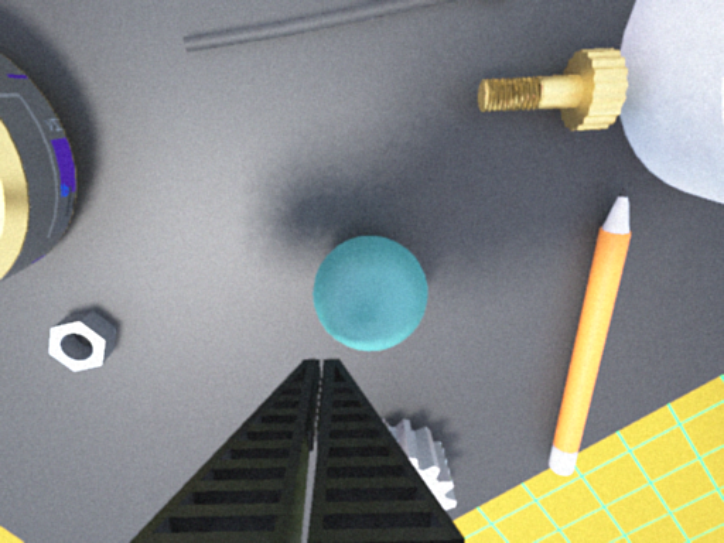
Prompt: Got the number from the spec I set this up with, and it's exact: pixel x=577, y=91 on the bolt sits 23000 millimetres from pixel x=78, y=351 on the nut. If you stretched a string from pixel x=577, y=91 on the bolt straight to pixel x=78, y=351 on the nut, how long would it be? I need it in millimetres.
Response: It looks closer to 203 millimetres, so I'd double-check that 23000 millimetres.

